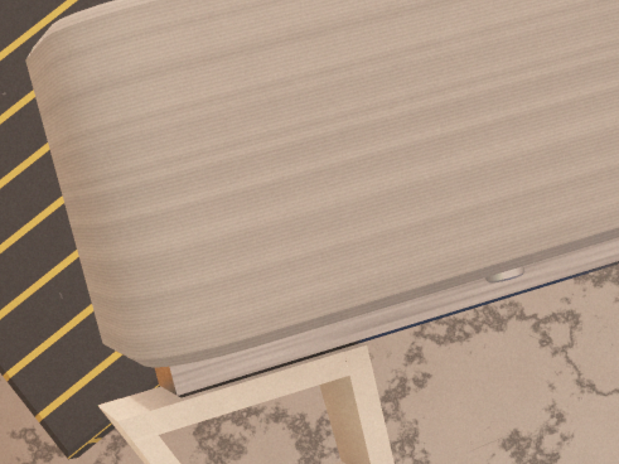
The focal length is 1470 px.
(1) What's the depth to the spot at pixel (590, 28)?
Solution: 18.1 centimetres
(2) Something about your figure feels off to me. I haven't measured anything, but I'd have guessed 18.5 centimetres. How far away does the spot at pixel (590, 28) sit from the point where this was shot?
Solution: 18.1 centimetres
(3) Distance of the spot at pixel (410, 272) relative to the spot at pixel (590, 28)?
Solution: 3.8 centimetres
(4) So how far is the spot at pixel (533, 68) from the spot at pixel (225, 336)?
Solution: 5 centimetres
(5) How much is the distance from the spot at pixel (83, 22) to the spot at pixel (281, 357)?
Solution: 5 centimetres
